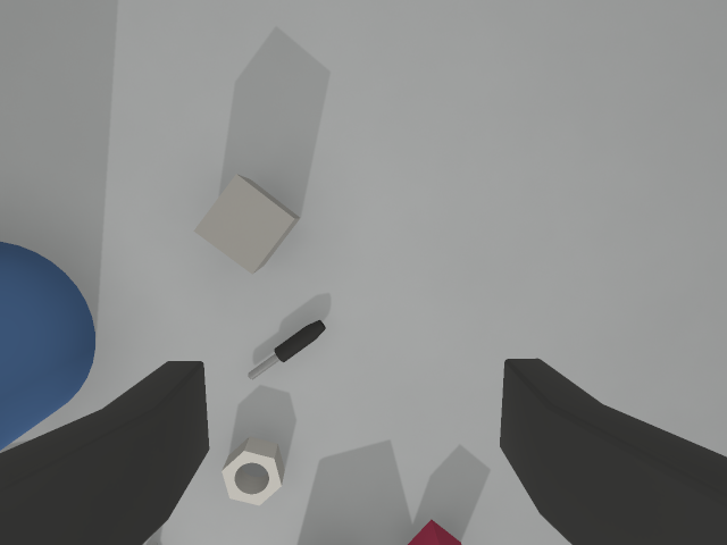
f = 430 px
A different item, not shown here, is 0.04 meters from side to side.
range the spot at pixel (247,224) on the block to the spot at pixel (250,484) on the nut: 0.132 meters
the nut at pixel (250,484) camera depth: 0.214 meters
